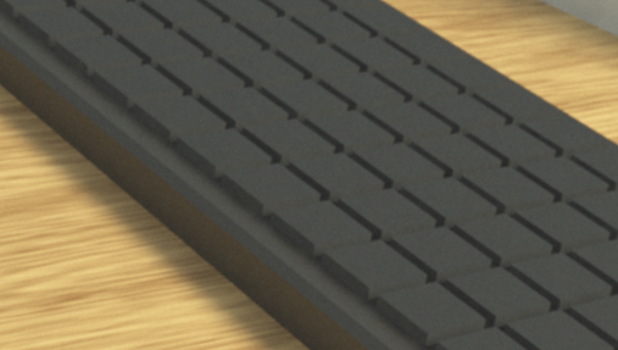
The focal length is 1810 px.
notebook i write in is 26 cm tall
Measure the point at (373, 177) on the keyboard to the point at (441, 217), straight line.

Roughly 2.1 cm

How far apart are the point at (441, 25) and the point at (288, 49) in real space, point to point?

Roughly 10 cm

